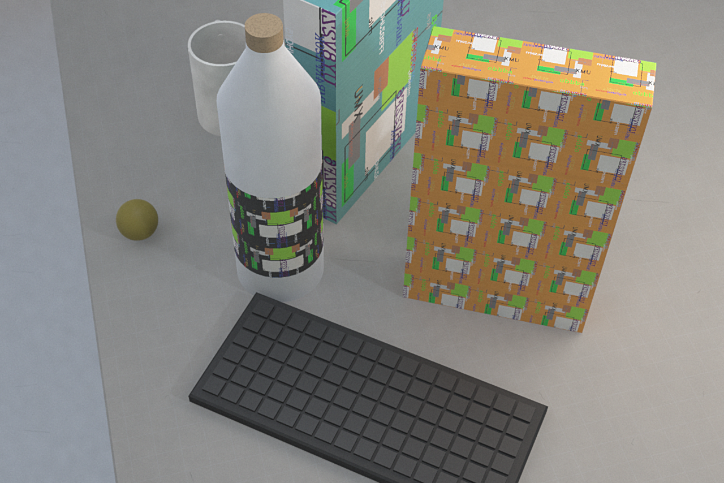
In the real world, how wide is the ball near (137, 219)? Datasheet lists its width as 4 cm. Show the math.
Physical span = 4.0 cm (as stated)
No estimate is needed, so the answer is 4.0 cm.
